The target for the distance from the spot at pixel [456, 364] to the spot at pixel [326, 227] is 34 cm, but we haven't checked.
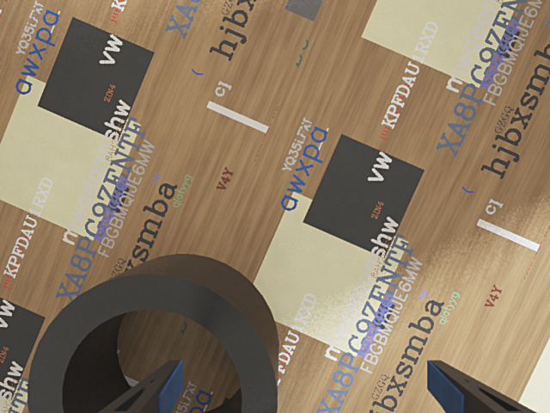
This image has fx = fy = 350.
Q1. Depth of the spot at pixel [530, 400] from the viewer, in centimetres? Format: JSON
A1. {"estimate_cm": 18.8}

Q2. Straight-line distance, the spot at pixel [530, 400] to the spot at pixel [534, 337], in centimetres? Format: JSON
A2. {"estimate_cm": 3.5}

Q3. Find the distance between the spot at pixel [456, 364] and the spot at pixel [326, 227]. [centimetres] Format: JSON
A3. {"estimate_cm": 10.3}

